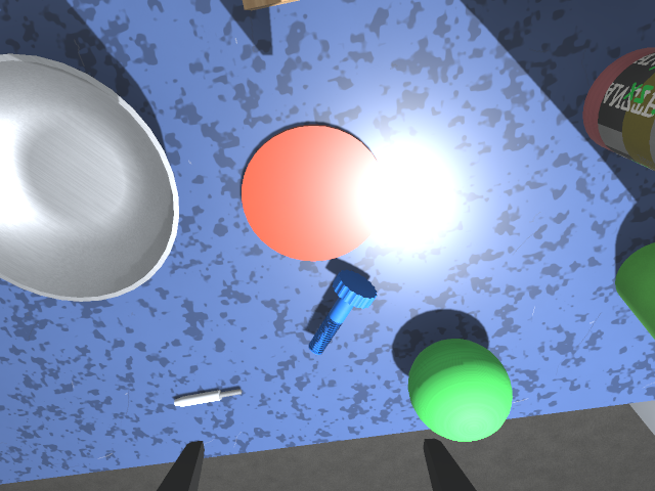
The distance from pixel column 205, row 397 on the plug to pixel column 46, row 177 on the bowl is 19.9cm.
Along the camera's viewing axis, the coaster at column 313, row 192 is 27.2cm out.
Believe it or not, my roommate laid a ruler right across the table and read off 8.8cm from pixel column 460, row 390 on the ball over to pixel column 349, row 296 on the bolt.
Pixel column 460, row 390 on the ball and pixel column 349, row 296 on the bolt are 8.8cm apart.
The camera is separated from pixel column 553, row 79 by 24.9cm.
